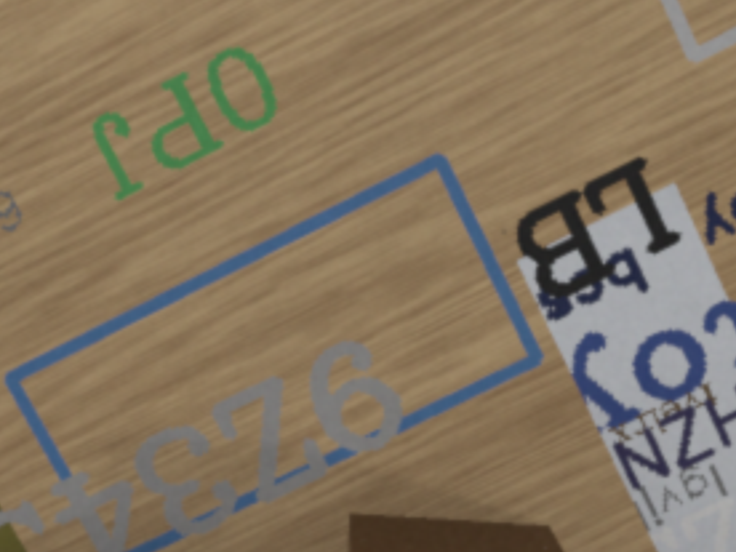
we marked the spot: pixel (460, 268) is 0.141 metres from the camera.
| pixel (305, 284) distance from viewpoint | 0.141 metres |
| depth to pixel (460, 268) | 0.141 metres |
